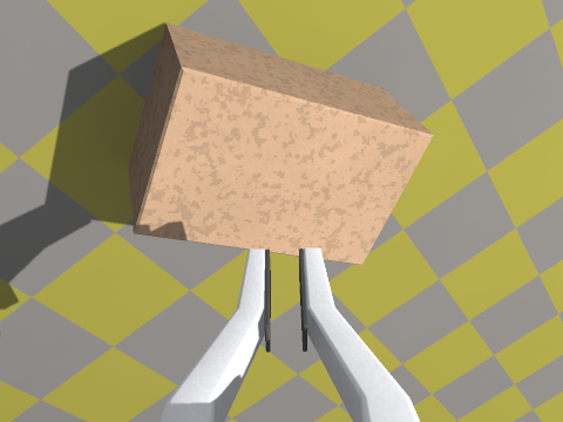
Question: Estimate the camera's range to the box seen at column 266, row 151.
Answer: Along the camera's viewing axis, the box seen at column 266, row 151 is 16 centimetres out.

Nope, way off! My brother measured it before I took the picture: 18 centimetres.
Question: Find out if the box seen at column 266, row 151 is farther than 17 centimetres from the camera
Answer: yes

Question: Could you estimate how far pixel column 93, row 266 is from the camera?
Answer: Relative to the camera, pixel column 93, row 266 sits at a depth of 24 centimetres.

